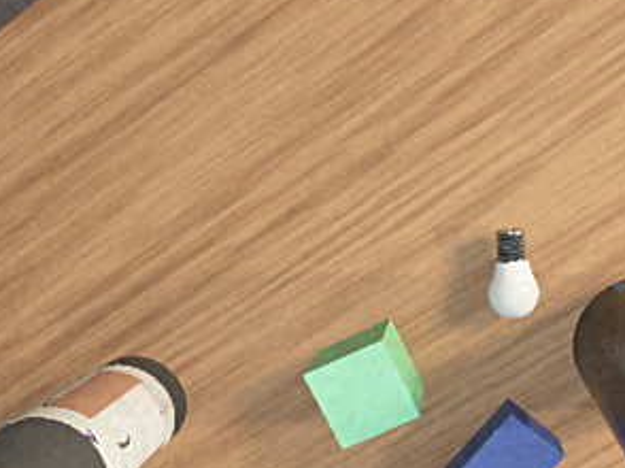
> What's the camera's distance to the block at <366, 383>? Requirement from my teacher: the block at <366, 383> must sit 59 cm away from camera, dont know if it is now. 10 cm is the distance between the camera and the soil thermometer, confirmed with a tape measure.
Looks like 27.4 cm.
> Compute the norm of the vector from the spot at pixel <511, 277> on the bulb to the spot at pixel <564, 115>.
Approximately 7.6 cm.
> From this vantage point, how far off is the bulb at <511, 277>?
I'd say 27.3 cm.
